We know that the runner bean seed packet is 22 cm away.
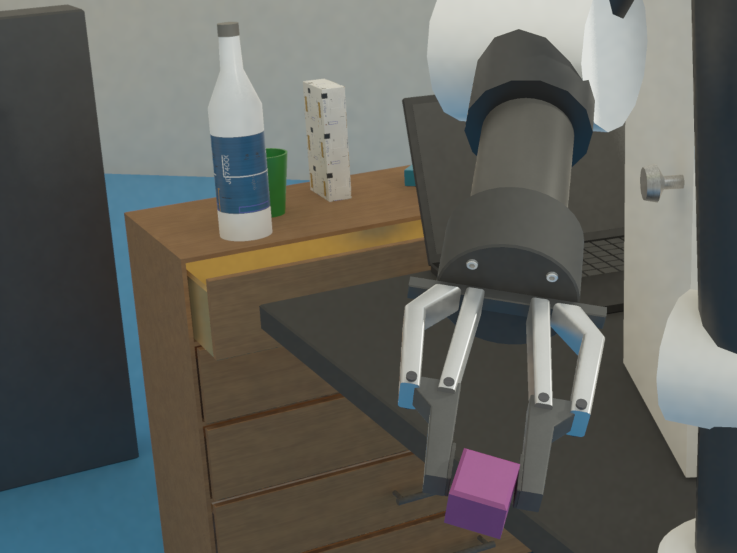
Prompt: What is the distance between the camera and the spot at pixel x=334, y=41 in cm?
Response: 452.7 centimeters

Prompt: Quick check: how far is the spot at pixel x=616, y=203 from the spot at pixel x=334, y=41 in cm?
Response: 312.2 centimeters

